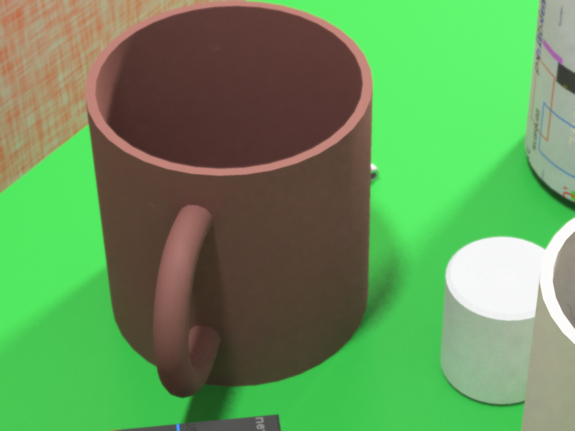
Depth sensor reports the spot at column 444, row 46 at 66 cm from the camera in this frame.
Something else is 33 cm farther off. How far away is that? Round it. 99 cm.
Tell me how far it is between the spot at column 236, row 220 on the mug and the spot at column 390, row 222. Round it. 12 cm.
